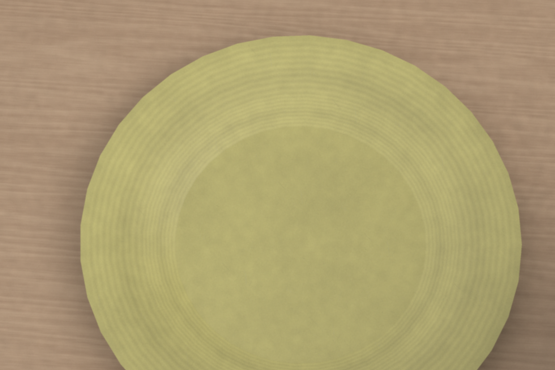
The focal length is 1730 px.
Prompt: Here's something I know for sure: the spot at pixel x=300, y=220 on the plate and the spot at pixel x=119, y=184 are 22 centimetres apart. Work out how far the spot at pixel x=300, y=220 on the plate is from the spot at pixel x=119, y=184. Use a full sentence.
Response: The direct distance between the spot at pixel x=300, y=220 on the plate and the spot at pixel x=119, y=184 works out to 22 centimetres.

